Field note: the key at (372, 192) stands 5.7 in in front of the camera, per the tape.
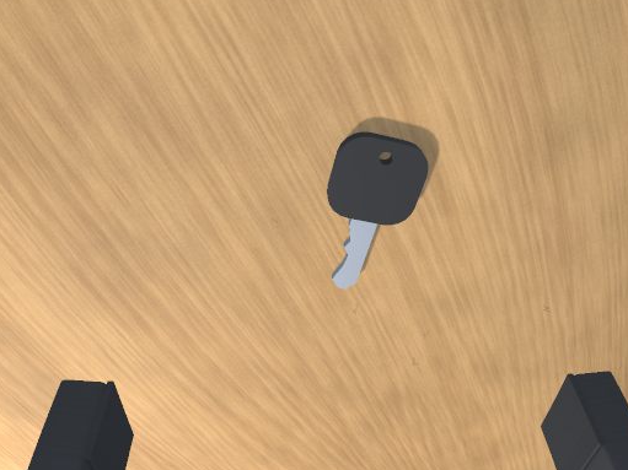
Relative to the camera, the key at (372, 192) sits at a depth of 5.7 in.
